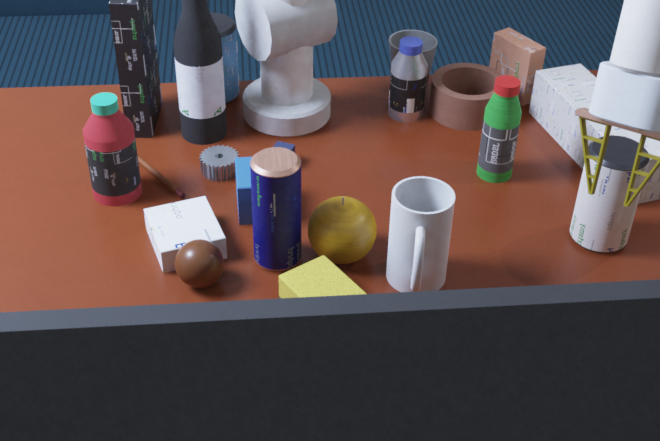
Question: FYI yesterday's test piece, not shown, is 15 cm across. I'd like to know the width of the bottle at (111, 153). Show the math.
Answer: Distance ≈ 109.7 cm
Endpoints: (86, 153), (135, 145)
Apparent size = √((135 − 86)² + (153 − 145)²) = 50 px
Focal length ≈ 940 px
True size = distance × apparent size / focal length = 109.7 × 50 / 940 = 5.8 cm
